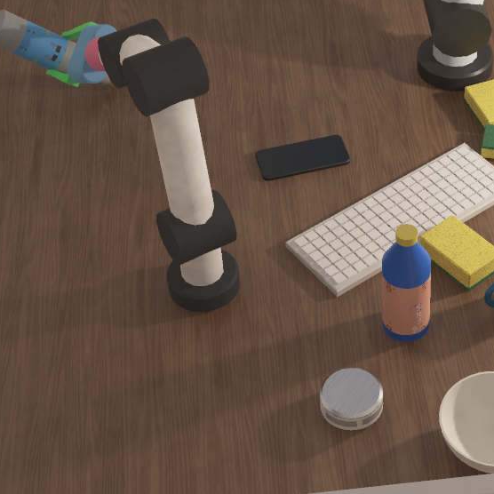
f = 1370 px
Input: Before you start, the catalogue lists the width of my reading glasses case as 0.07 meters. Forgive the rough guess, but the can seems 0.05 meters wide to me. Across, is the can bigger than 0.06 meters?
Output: yes
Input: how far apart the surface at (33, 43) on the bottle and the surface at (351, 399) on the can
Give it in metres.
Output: 0.84 meters
